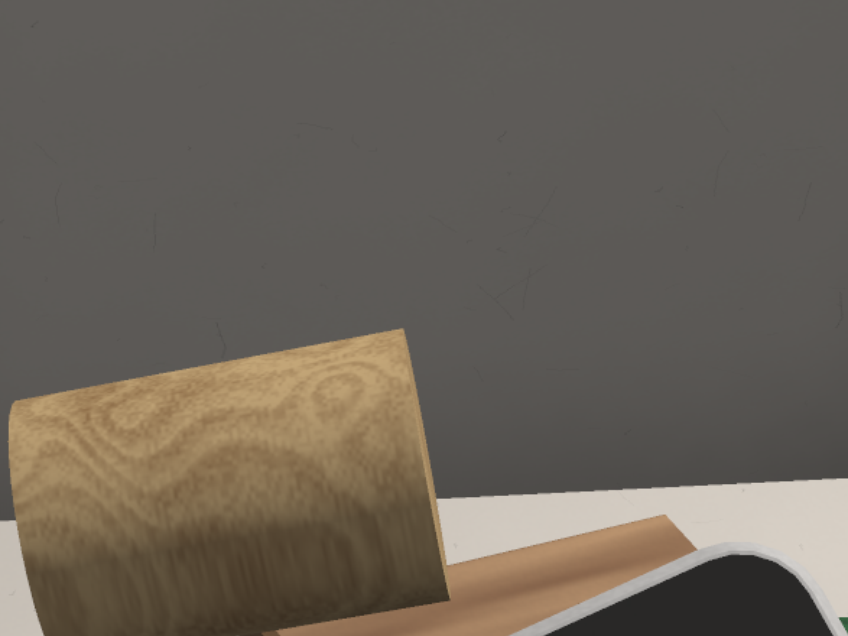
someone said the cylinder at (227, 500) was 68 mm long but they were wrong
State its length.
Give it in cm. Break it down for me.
Distance from the camera ≈ 30.7 cm
Endpoints: (19, 535), (429, 464)
Apparent size = √((429 − 19)² + (535 − 464)²) = 416 px
Focal length ≈ 2820 px
Physical size = distance from the camera × apparent size ÷ focal length = 30.7 × 416 ÷ 2820 = 4.5 cm
